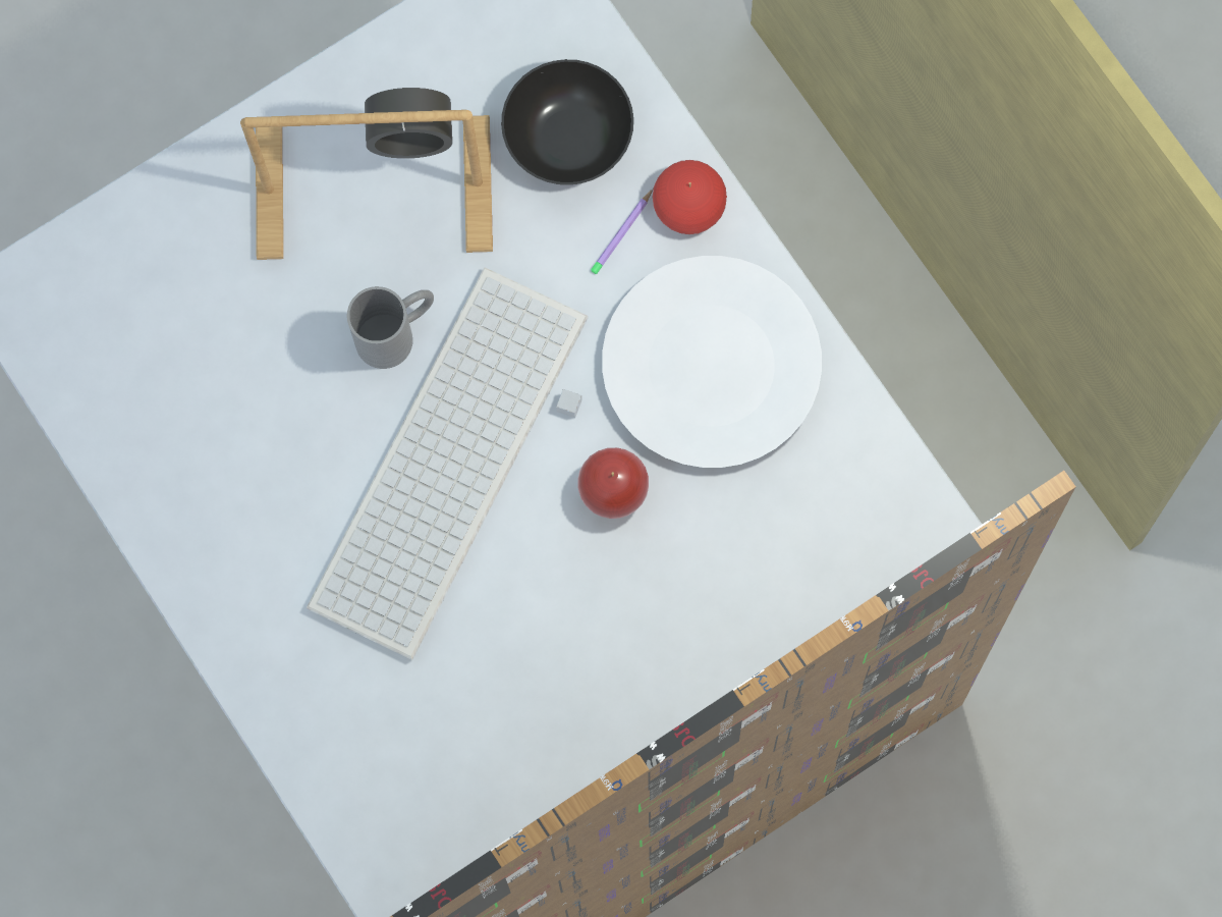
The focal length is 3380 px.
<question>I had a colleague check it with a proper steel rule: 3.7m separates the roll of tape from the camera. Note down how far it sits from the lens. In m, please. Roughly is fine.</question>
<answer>3.7</answer>
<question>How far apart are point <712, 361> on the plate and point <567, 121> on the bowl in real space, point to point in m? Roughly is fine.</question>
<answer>0.3</answer>
